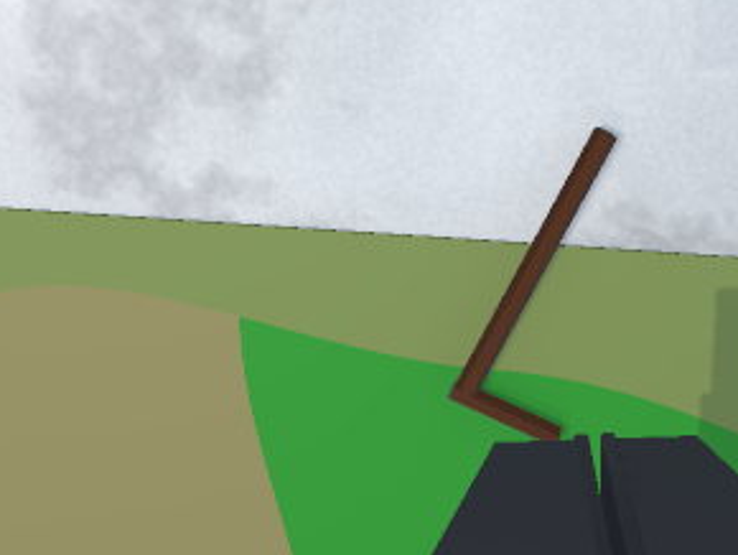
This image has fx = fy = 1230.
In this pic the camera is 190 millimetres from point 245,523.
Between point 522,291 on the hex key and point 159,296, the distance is 52 millimetres.
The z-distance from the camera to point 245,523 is 190 millimetres.
